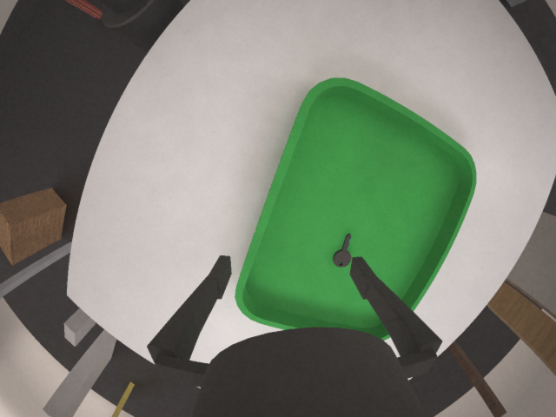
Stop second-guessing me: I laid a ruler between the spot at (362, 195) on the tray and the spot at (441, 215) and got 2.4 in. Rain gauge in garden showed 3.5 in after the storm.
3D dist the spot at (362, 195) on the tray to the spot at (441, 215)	2.4 in
